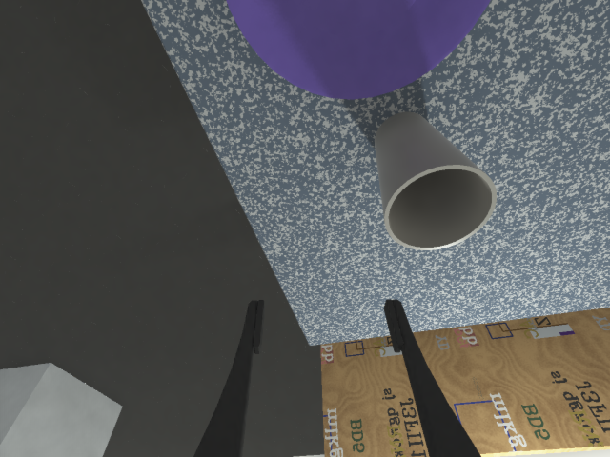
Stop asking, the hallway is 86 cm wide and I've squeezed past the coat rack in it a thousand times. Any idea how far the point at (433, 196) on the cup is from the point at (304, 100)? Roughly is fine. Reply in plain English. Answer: I'd say 14 cm.
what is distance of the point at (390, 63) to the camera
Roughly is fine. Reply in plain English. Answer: 25 cm.
